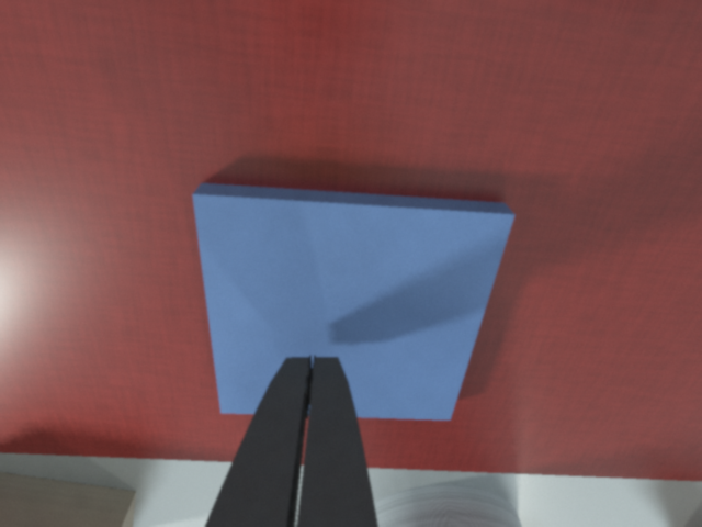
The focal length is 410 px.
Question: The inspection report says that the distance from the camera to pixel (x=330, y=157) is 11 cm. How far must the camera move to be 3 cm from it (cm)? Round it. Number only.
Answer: 8

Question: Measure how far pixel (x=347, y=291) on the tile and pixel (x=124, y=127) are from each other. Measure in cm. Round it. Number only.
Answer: 7

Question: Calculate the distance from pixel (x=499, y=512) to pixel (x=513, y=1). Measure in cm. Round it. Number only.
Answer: 20

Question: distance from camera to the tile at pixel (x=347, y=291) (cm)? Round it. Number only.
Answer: 12

